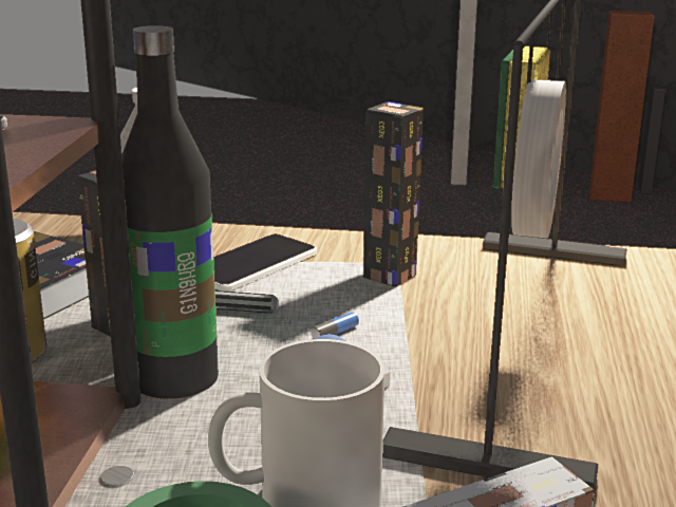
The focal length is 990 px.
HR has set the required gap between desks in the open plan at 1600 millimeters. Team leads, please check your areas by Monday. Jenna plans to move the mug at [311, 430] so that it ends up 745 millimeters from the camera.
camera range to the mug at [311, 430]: 642 millimeters
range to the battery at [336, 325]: 940 millimeters
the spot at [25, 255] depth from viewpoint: 855 millimeters
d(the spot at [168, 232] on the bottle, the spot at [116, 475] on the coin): 189 millimeters
